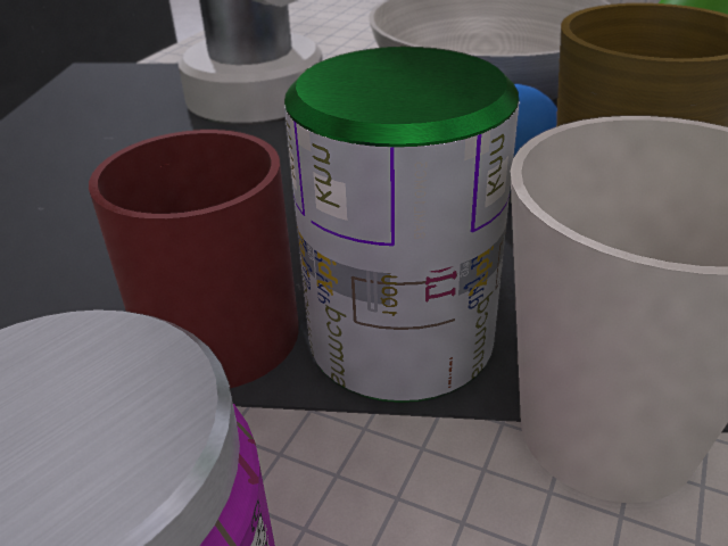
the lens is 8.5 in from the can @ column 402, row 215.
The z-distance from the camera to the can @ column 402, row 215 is 8.5 in.
